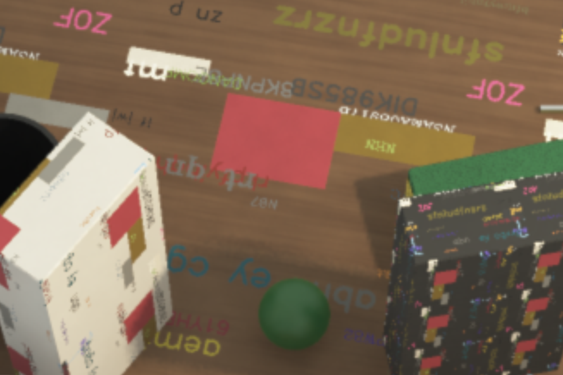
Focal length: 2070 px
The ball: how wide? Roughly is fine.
4cm
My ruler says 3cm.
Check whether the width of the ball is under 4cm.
Yes
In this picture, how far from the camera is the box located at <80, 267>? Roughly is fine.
78cm
